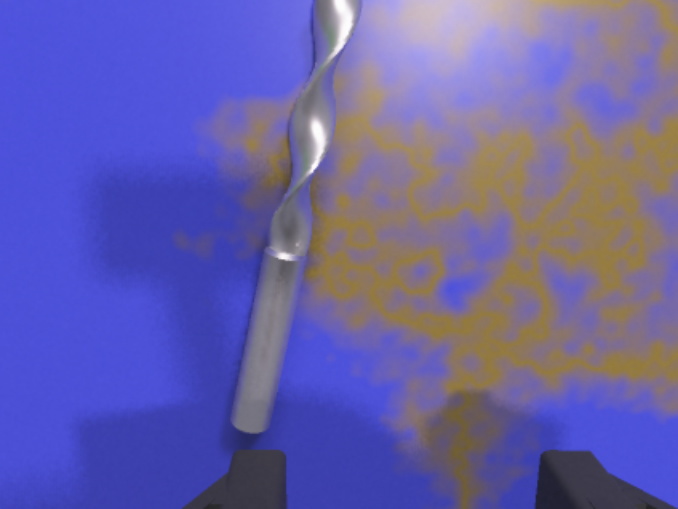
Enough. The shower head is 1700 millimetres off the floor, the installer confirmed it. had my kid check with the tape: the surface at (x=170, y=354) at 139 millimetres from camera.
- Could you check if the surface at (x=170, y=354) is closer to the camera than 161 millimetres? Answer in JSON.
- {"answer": true}
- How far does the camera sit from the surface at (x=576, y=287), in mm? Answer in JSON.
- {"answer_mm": 135}
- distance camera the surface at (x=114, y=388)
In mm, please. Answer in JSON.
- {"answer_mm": 141}
